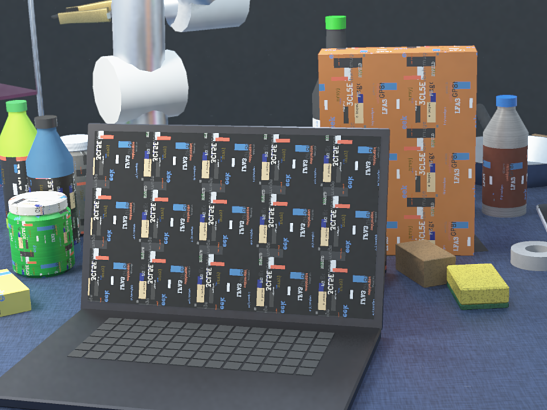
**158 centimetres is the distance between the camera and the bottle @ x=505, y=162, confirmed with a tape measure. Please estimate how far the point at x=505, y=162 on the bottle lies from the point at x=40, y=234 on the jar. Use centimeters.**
68.2 centimetres

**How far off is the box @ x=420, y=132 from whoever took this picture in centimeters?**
139.6 centimetres

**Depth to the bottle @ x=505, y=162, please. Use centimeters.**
158 centimetres

